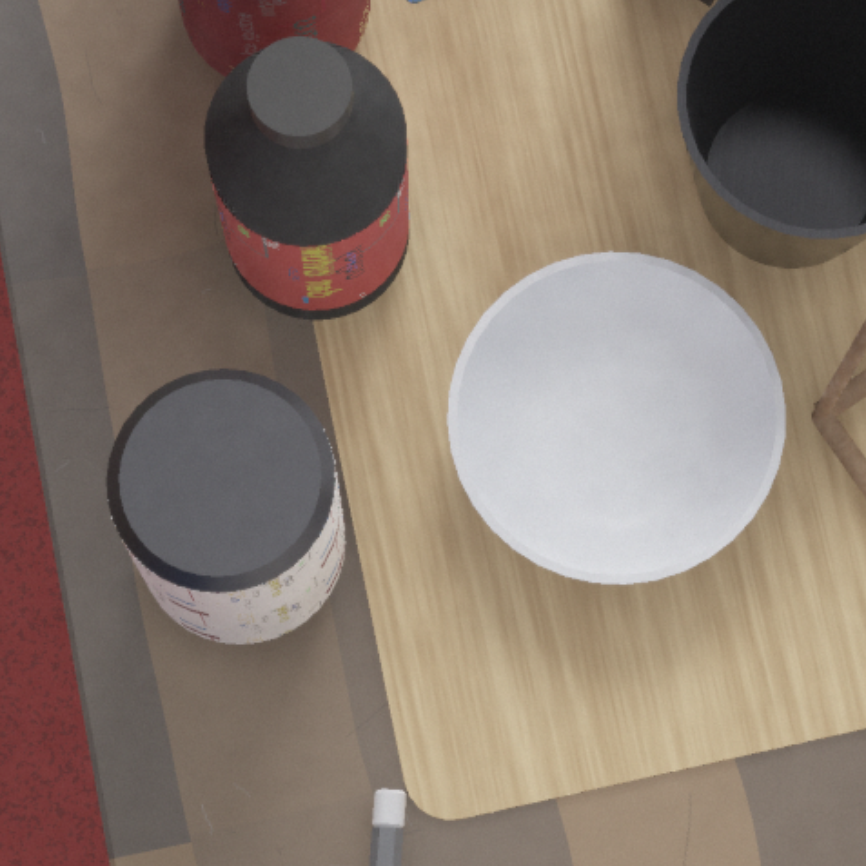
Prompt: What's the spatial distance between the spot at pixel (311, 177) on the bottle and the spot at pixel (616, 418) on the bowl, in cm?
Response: around 16.9cm

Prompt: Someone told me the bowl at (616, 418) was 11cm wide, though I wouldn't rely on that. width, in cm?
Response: around 10.8cm

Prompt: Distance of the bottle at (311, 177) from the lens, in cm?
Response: around 93.8cm

